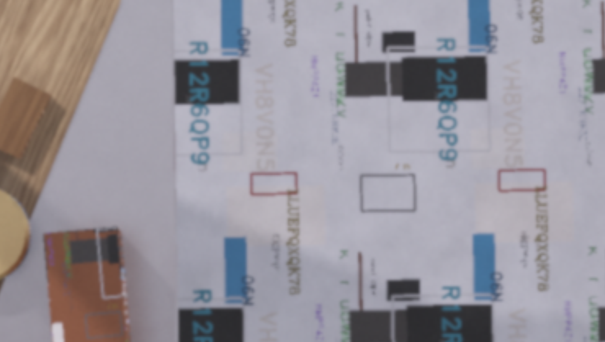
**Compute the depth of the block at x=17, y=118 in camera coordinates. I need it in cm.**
217

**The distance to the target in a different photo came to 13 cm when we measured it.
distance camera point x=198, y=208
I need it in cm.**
285

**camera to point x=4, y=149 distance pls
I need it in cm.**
216

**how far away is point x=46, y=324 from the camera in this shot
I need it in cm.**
218

